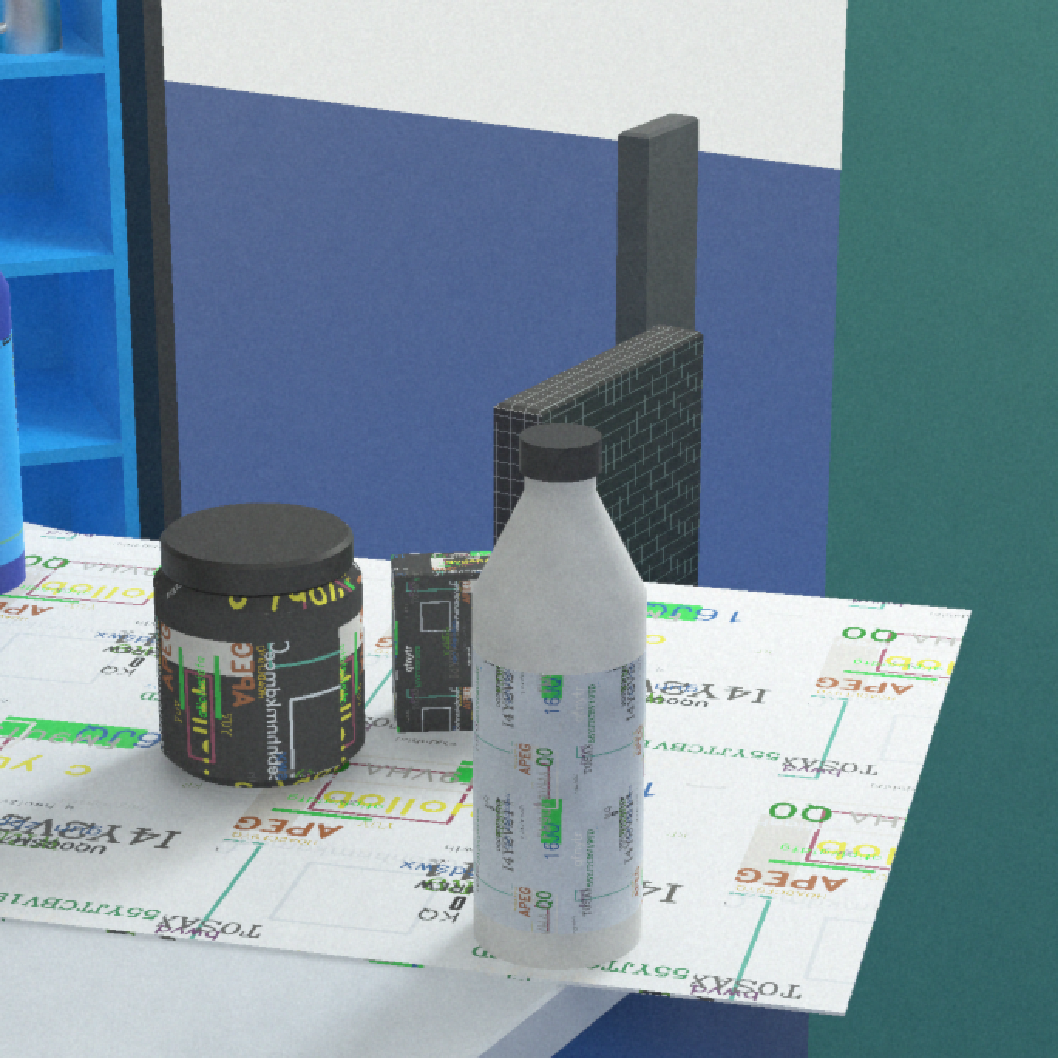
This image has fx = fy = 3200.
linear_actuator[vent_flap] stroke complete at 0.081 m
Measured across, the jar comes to 0.09 m.
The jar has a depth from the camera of 1.33 m.
